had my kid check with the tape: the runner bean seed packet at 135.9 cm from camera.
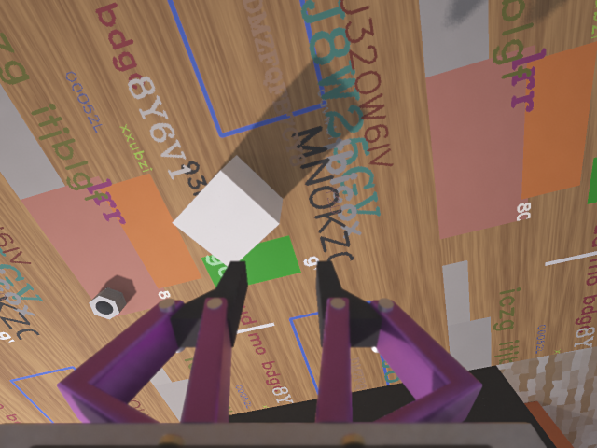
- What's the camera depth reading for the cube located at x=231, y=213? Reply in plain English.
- The range from the camera to the cube located at x=231, y=213 is 14.9 cm.
